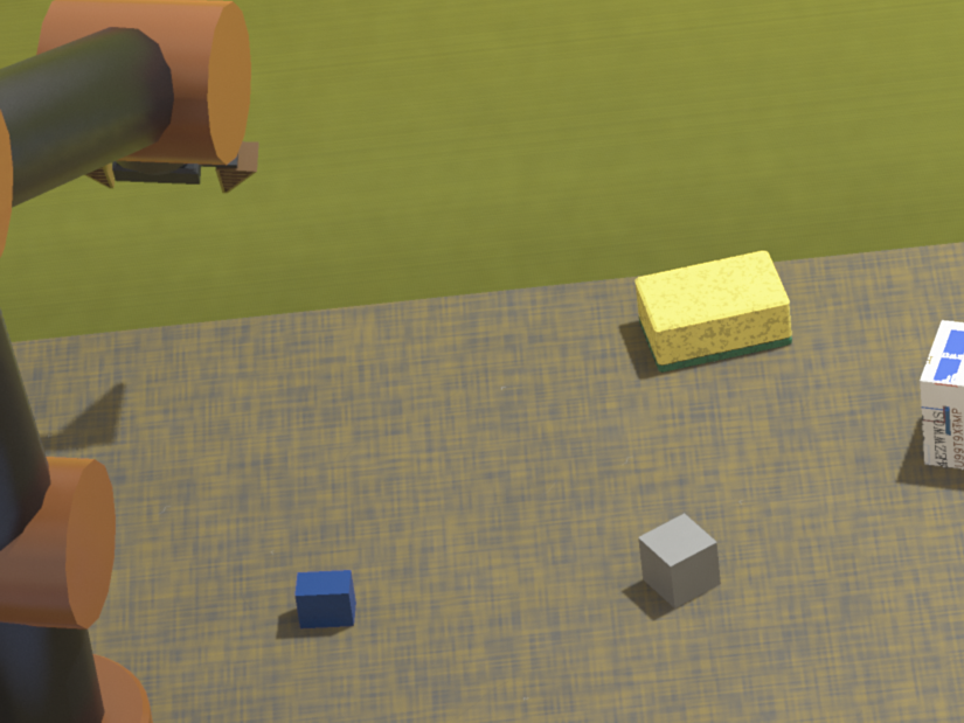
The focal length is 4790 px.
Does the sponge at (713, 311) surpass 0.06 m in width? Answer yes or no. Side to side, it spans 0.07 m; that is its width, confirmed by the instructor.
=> Yes
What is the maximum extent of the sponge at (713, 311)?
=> 0.1 m
